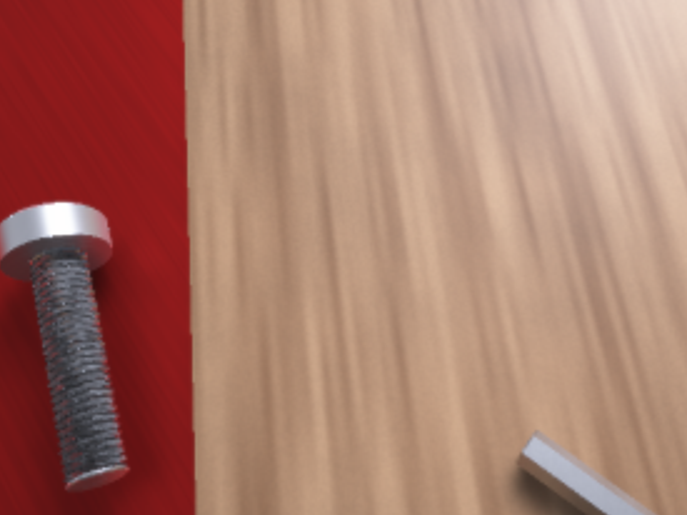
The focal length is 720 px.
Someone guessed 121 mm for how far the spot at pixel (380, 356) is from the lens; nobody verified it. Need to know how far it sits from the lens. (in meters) Somewhere near 0.152 m.
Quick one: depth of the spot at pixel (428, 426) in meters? 0.145 m.
